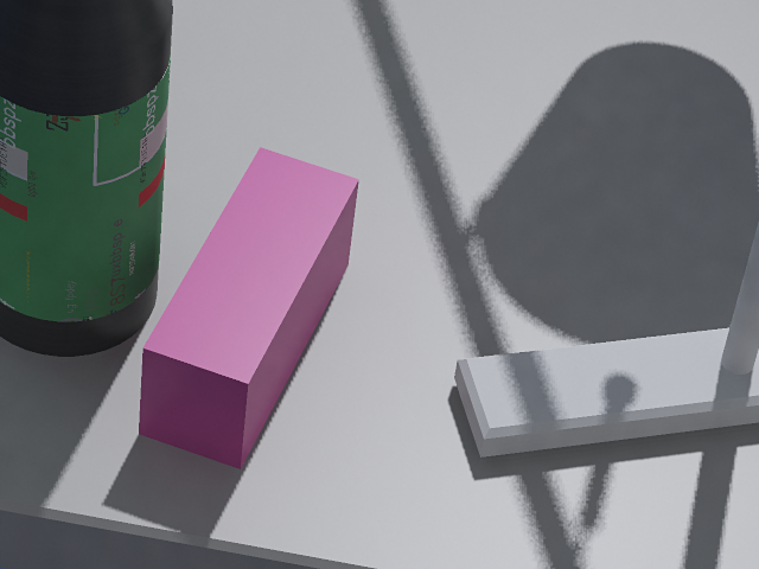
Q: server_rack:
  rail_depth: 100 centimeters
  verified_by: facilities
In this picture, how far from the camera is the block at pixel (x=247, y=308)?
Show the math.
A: Physical span ≈ 9.4 cm
Edge pixels: (172, 444), (319, 166)
Apparent span = √((319 − 172)² + (444 − 166)²) = 314 px
Focal length ≈ 2880 px
Depth = focal length × physical span / apparent span = 2880 × 9.4 / 314 = 86.2 cm
